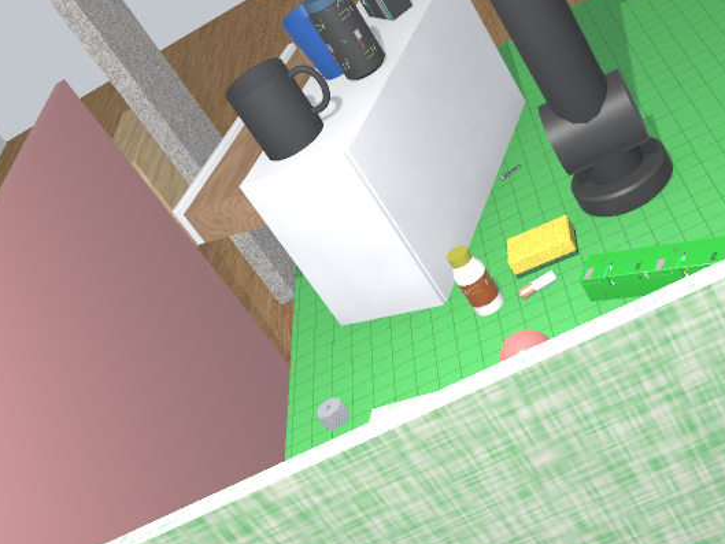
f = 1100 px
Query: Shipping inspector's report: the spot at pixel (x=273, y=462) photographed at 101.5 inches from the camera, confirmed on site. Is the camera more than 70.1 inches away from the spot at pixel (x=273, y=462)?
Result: yes
